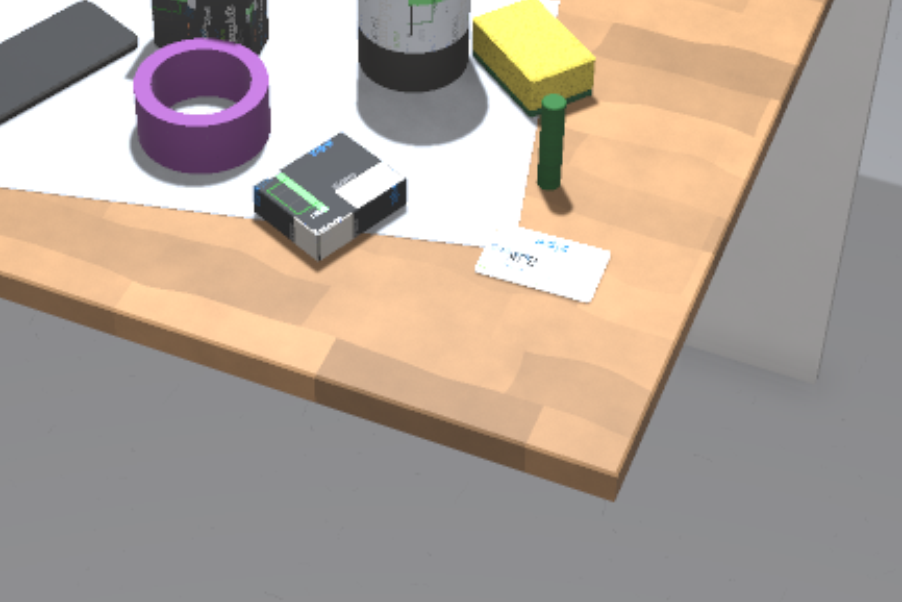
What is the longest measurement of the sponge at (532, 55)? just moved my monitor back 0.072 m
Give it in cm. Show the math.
Distance from the camera: about 166.3 cm
Edges: (492, 11), (574, 100)
Size in pixels = sqrt((574 - 492)^2 + (100 - 11)^2) = 121 px
Focal length: about 2140 px
Real size = distance from the camera * size in pixels / focal length = 166.3 * 121 / 2140 = 9.4 cm
